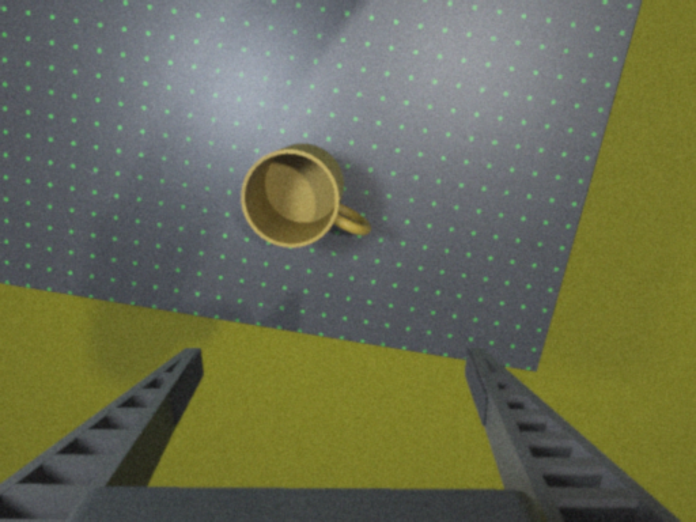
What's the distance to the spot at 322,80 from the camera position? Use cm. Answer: 53
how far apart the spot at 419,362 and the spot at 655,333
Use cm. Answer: 63
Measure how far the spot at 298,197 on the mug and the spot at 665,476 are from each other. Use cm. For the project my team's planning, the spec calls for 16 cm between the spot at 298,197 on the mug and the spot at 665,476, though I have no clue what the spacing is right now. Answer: 152
